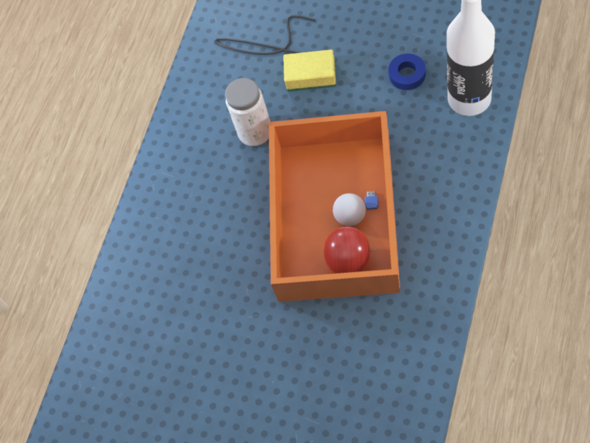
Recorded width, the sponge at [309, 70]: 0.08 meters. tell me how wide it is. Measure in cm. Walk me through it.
Physical span ≈ 8.0 cm (from the question)
There's nothing to calculate: the width is 8.0 cm.
